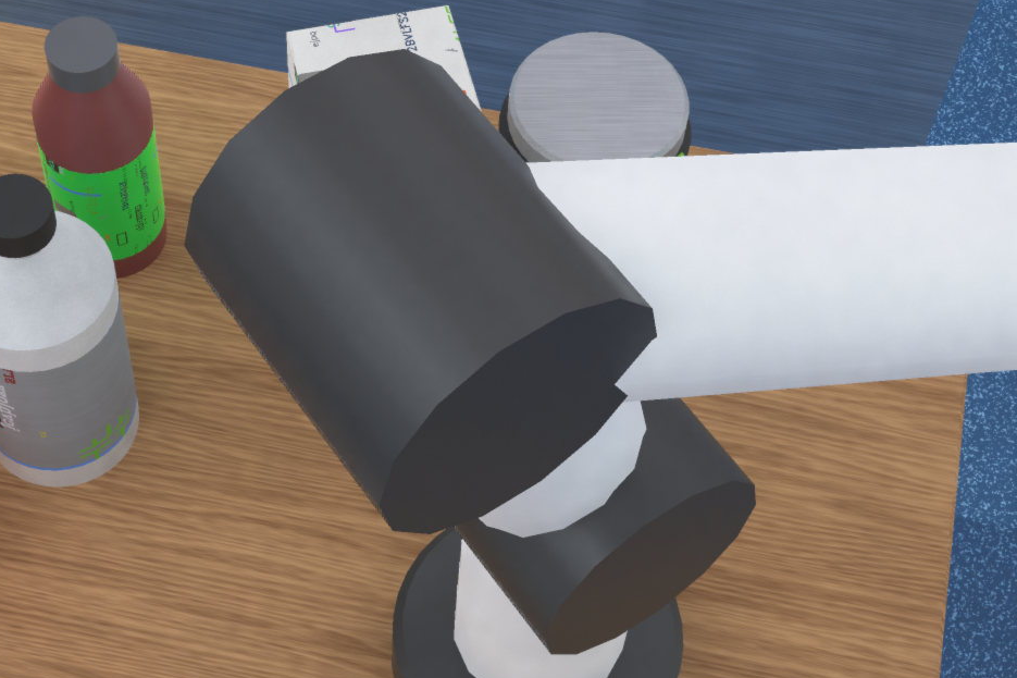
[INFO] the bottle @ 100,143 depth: 0.89 m.
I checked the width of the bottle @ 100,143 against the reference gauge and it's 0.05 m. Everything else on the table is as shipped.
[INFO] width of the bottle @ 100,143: 0.05 m.
